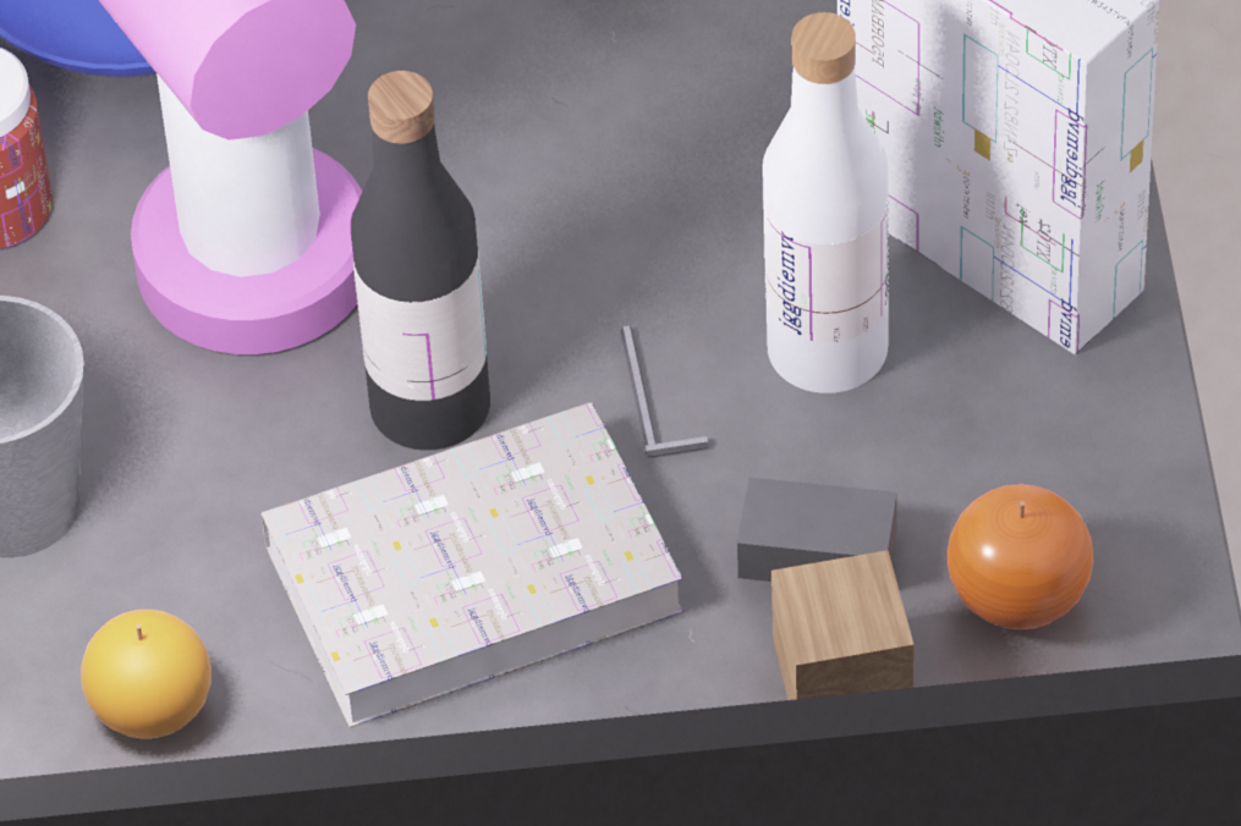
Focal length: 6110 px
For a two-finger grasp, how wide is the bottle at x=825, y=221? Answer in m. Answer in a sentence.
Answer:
The true width of the bottle at x=825, y=221 is 0.06 meters.
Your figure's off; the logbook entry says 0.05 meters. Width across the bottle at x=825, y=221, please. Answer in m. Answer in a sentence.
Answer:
The true width of the bottle at x=825, y=221 is 0.05 meters.
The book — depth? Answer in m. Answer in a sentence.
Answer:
The book is at a depth of 2.5 meters.
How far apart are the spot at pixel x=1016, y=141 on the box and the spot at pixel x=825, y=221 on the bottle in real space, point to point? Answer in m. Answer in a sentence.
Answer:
Measured point to point, the spot at pixel x=1016, y=141 on the box and the spot at pixel x=825, y=221 on the bottle are 0.09 meters apart.
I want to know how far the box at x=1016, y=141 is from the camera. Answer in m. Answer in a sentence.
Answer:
Measured from the camera, the box at x=1016, y=141 is 2.51 meters away.
